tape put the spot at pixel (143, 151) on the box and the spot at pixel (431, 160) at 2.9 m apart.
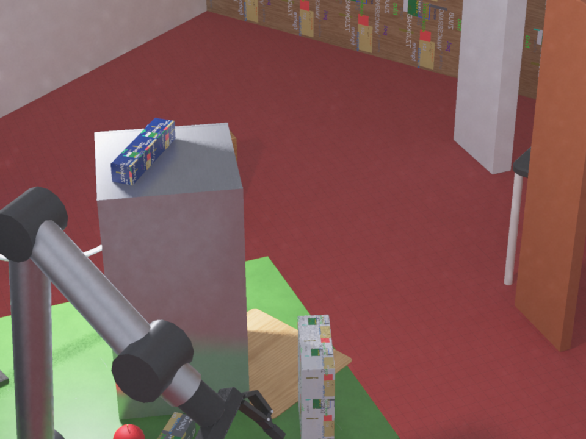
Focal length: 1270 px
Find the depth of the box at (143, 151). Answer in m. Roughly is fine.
~2.3 m
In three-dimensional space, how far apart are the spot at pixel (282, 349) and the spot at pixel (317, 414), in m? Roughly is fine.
~0.4 m
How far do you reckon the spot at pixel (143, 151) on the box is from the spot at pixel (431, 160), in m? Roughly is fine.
2.9 m
